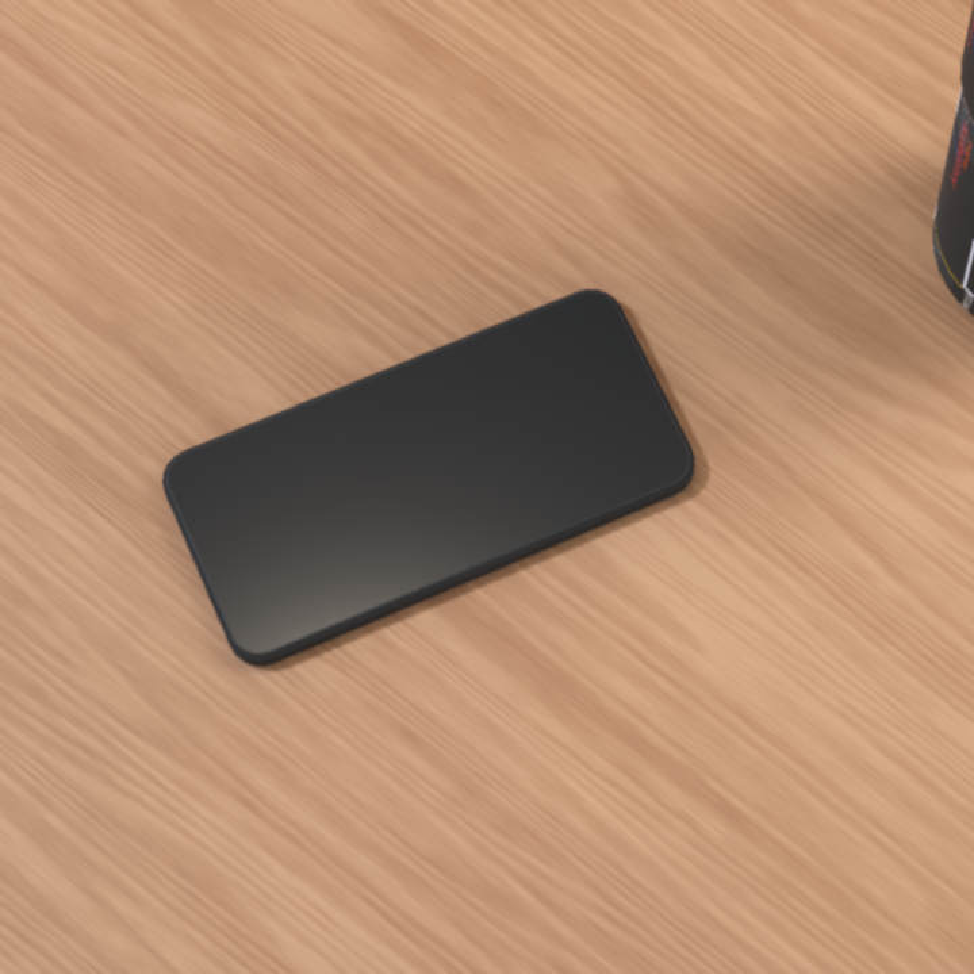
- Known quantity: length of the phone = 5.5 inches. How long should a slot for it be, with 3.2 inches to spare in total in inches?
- 8.7 inches.
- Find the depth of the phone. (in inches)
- 32.9 inches.
